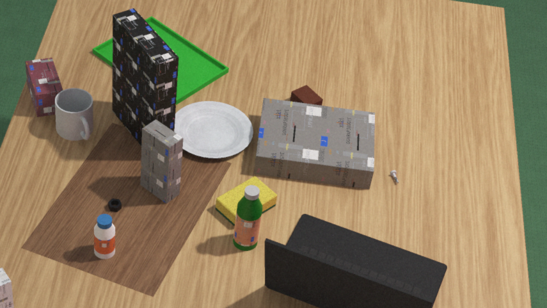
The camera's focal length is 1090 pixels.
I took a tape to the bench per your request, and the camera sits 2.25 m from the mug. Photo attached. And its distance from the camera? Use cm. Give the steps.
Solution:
Distance = 225.0 cm (your figure)
There's nothing to calculate: the depth is 225.0 cm.
